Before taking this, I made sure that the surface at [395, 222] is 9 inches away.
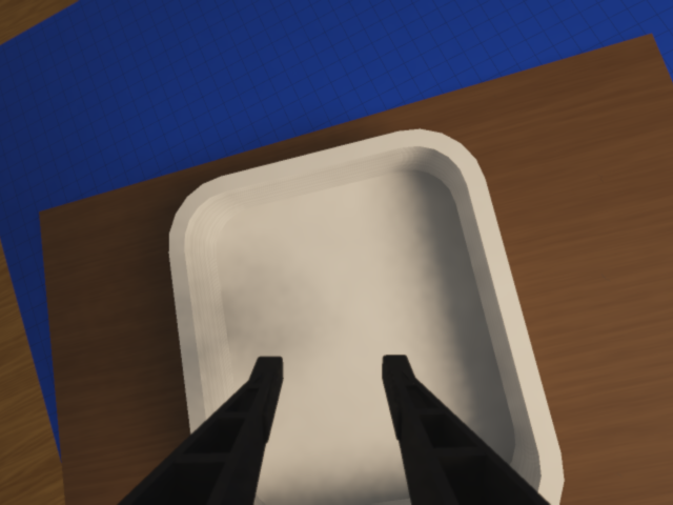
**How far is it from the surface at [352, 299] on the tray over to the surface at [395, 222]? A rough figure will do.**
approx. 2 inches

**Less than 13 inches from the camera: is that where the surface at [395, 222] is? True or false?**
true

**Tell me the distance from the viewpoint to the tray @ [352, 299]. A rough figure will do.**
approx. 9 inches

